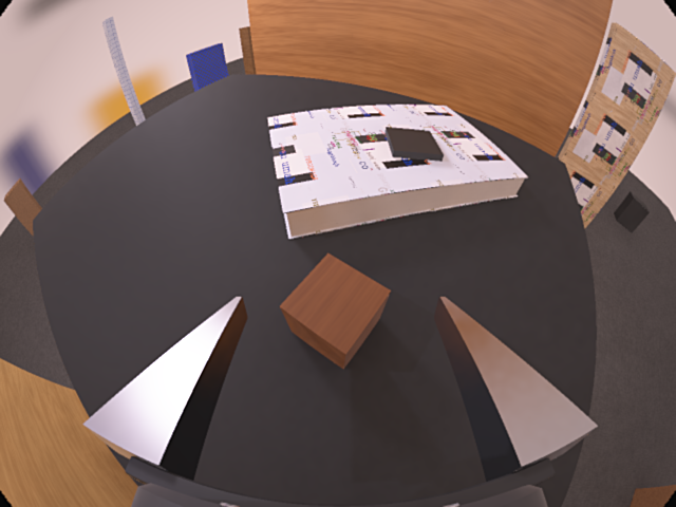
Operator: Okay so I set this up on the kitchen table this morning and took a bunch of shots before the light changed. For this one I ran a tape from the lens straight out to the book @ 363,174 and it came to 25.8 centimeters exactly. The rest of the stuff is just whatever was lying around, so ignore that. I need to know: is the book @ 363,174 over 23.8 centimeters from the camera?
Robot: yes
